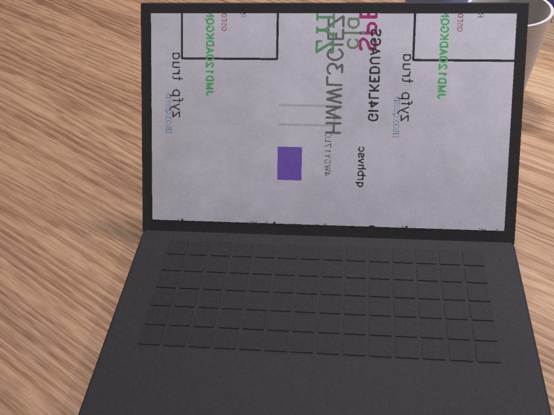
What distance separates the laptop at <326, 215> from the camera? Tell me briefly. I'd say 0.594 meters.
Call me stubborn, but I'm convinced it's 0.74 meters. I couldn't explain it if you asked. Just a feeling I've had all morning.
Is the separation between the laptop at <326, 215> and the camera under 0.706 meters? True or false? true
